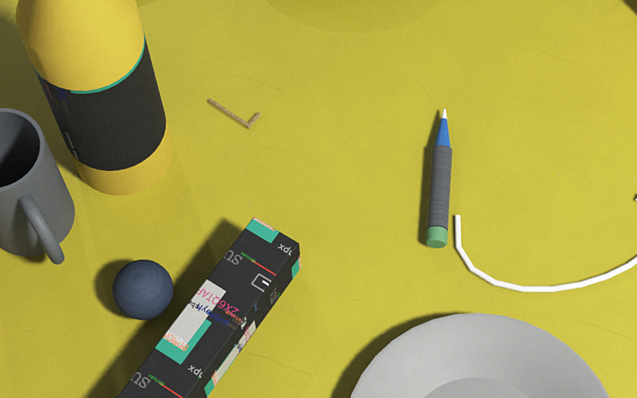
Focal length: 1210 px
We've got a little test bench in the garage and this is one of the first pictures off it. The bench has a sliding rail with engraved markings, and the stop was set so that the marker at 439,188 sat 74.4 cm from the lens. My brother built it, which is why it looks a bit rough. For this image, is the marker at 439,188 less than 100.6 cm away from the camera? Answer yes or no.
Yes.
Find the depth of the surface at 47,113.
That's 79 cm.
